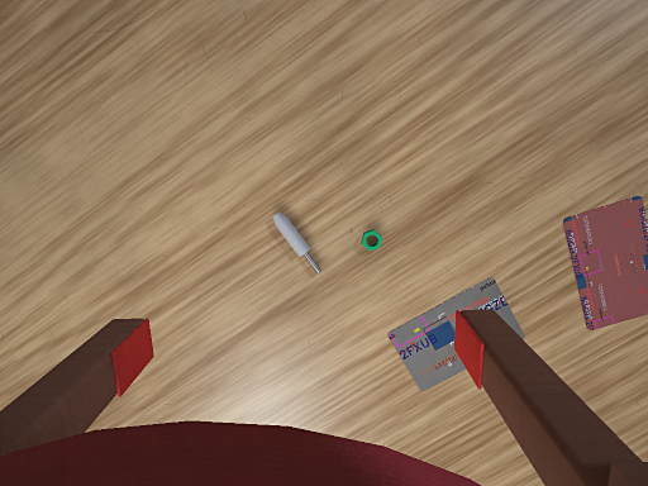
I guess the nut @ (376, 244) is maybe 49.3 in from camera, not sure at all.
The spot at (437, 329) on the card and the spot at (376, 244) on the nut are 3.1 in apart.
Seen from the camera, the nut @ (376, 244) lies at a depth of 11.3 in.
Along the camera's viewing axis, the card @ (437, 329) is 11.9 in out.
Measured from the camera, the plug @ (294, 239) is 11.2 in away.
